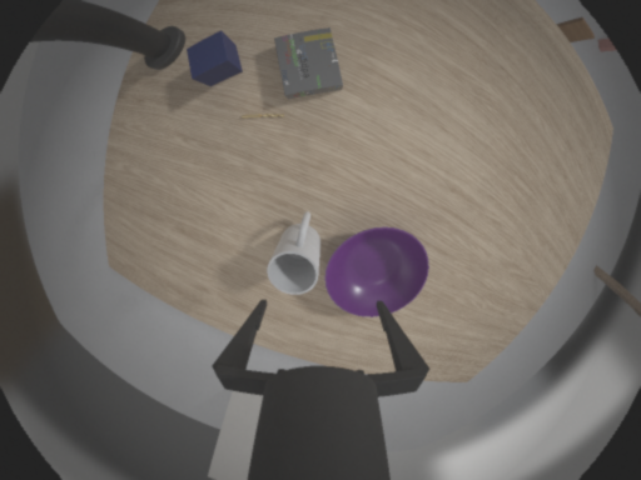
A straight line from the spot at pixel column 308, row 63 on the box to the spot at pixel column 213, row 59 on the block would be 13 centimetres long.
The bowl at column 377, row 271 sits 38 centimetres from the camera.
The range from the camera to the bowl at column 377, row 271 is 38 centimetres.
